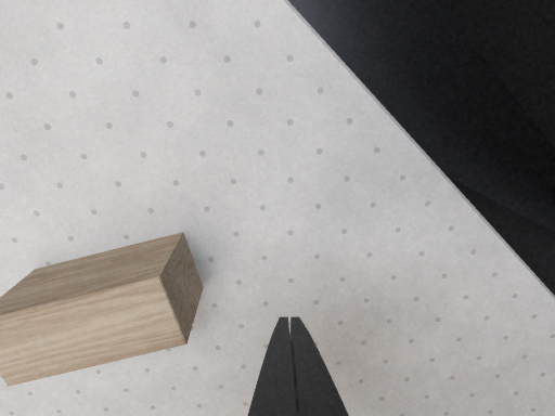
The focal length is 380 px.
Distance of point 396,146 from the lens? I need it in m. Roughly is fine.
0.23 m.
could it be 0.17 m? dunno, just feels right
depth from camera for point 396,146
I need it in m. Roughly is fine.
0.23 m.
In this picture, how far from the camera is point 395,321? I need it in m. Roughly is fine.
0.27 m.
